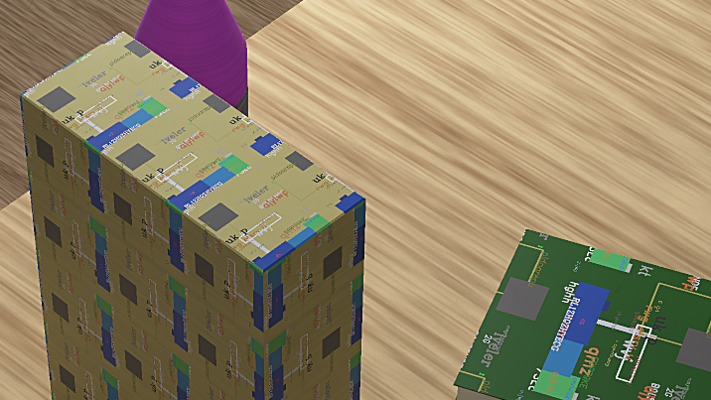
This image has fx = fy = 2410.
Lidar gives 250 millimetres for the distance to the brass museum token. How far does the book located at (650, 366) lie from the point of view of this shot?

1257 millimetres

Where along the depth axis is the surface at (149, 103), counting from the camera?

1102 millimetres

